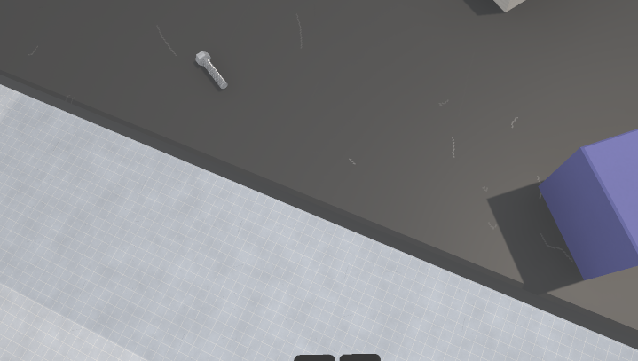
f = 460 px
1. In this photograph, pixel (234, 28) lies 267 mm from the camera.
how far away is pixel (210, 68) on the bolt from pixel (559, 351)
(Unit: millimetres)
1084 mm
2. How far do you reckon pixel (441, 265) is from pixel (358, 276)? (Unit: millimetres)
922 mm
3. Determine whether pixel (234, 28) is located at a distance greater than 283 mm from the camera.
no
